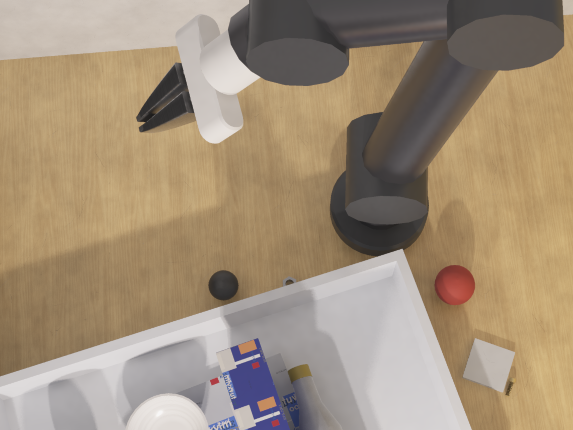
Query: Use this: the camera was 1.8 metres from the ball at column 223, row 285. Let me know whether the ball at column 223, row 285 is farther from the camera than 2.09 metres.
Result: Nope
